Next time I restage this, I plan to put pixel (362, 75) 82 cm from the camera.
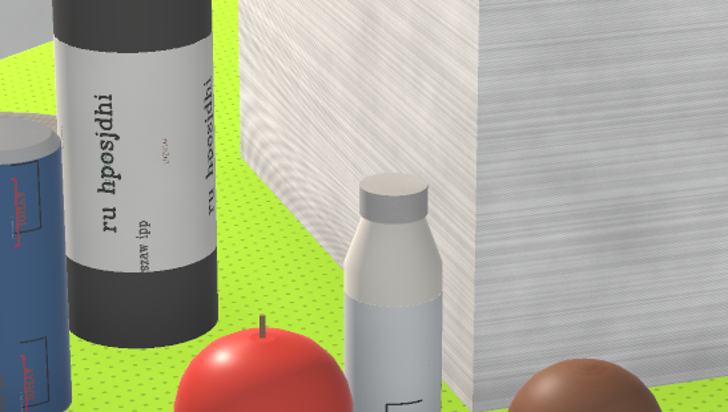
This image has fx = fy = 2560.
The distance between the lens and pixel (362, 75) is 127 cm.
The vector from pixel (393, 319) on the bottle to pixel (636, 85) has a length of 15 cm.
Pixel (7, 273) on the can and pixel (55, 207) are 4 cm apart.
